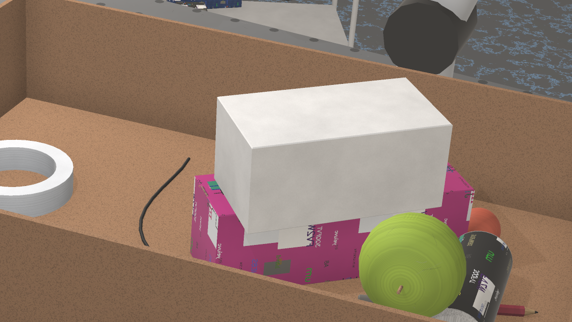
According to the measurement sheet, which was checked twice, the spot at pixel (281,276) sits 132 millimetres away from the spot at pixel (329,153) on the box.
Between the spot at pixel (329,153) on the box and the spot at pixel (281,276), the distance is 132 millimetres.
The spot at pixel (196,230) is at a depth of 1060 millimetres.
